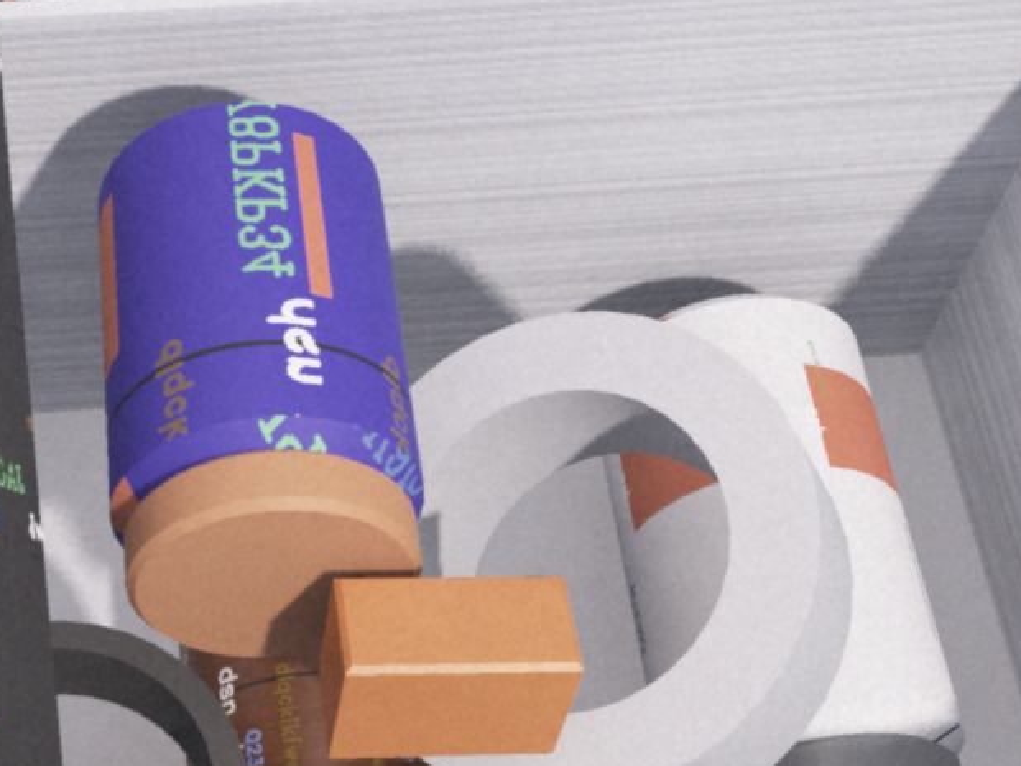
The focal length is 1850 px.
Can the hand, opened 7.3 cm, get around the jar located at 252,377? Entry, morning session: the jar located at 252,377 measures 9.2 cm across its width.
Nope.
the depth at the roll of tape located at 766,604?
55 cm.
